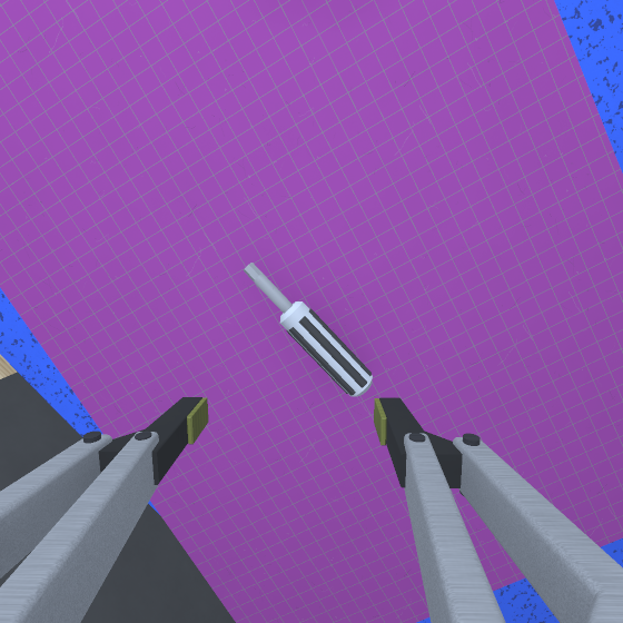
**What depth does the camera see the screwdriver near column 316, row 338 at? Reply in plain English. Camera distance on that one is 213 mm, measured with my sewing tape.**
The camera is 213 mm from the screwdriver near column 316, row 338.

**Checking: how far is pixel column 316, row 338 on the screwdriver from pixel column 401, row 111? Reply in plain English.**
I get 134 mm.

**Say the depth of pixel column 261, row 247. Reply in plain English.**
223 mm from the camera.

